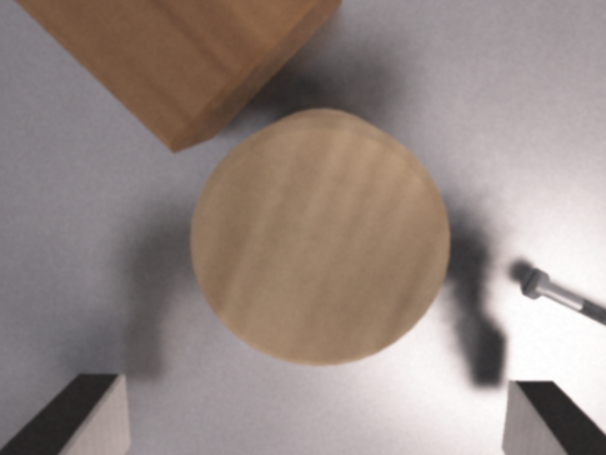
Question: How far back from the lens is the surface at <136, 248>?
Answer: 9.5 centimetres

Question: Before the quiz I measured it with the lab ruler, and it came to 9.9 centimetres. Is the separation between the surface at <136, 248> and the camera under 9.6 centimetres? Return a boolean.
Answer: false

